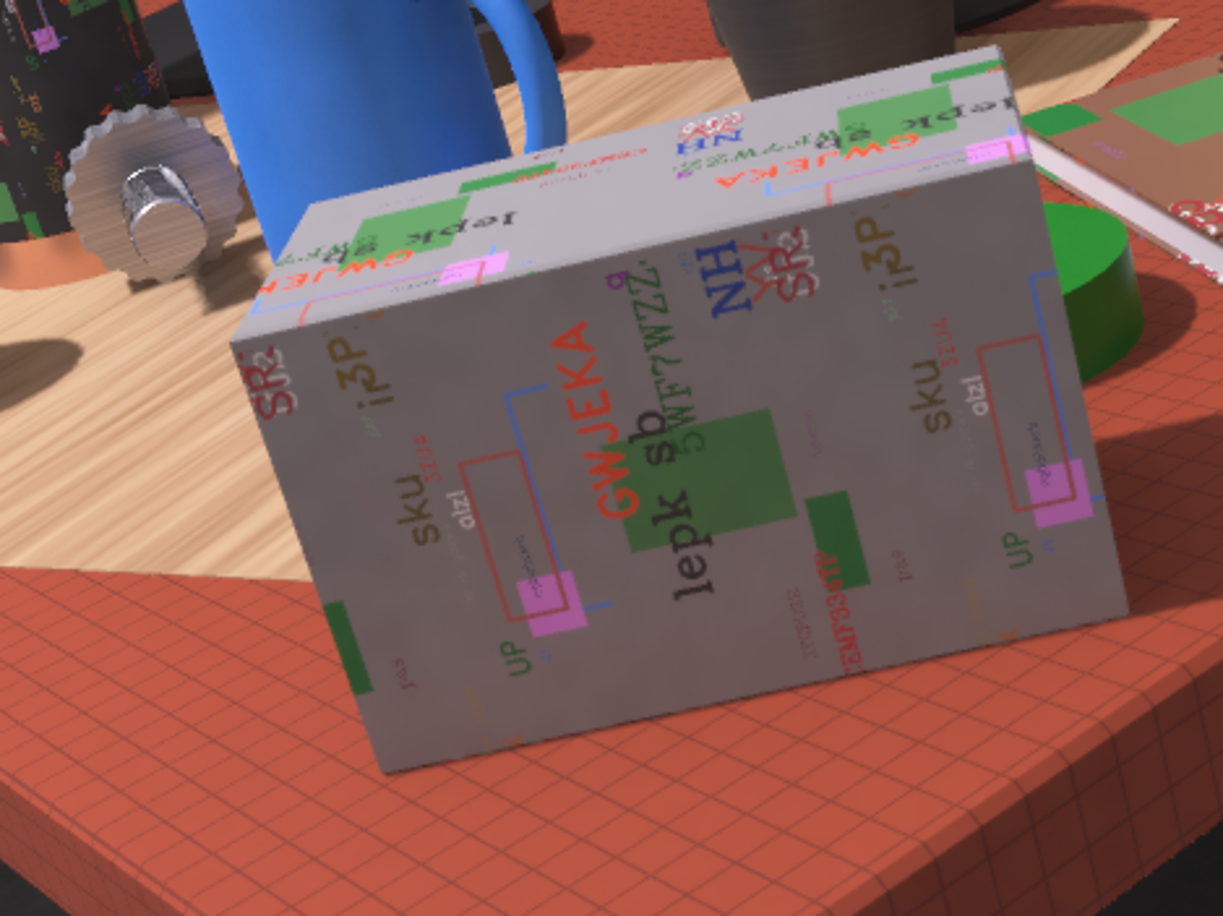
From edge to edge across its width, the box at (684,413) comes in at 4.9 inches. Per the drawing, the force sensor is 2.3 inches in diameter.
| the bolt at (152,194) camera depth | 26.2 inches |
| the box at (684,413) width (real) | 4.9 inches |
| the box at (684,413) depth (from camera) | 15.2 inches |
